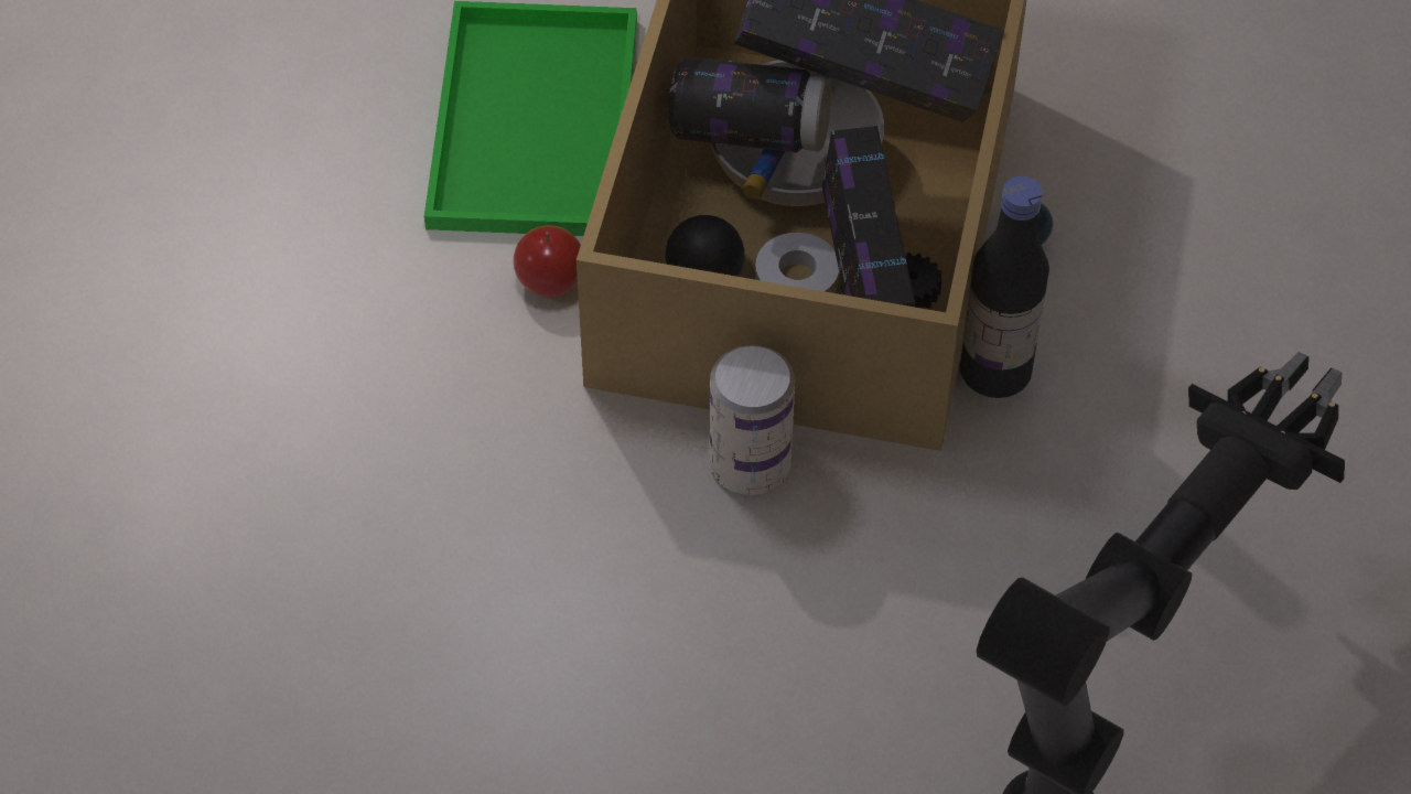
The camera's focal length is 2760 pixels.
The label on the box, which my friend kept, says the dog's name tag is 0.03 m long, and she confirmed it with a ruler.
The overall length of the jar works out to 0.13 m.
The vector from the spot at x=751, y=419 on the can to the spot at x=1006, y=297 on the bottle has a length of 0.23 m.
